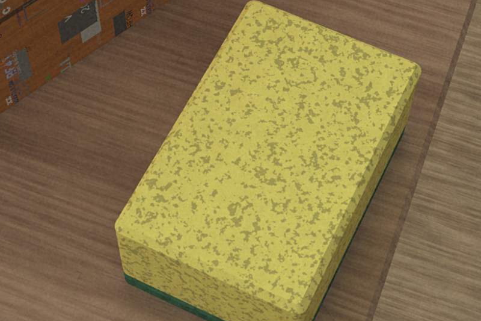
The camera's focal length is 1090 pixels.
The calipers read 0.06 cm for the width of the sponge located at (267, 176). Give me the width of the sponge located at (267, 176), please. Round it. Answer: I think there's been a mix-up: it looks like 0.06 meters, not 0.06 cm.
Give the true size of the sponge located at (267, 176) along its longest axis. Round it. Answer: Roughly 0.09 meters
